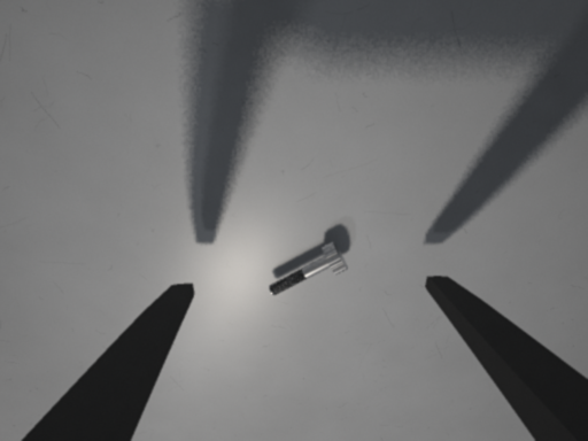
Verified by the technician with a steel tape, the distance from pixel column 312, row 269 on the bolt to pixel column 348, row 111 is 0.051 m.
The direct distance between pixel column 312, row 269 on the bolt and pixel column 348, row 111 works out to 0.051 m.
